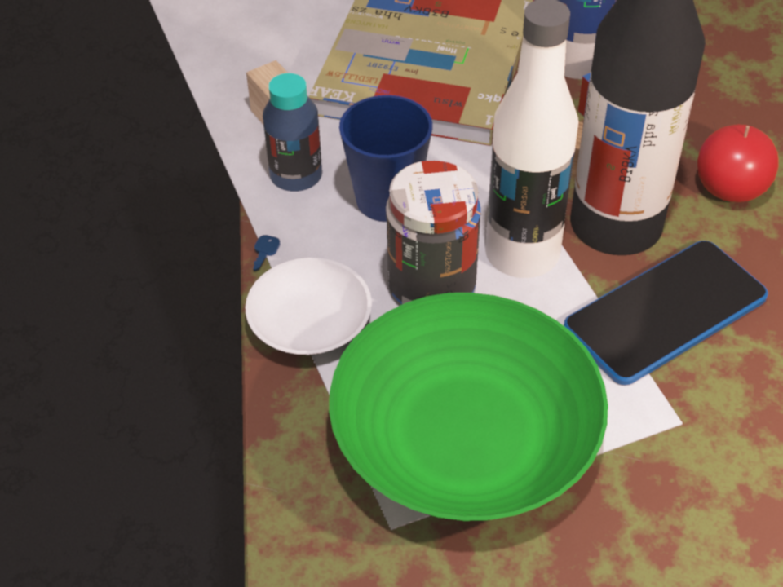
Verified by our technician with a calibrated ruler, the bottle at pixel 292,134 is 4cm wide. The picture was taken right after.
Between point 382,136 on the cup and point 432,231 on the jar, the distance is 15cm.
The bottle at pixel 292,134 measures 4cm across.
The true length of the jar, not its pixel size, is 9cm.
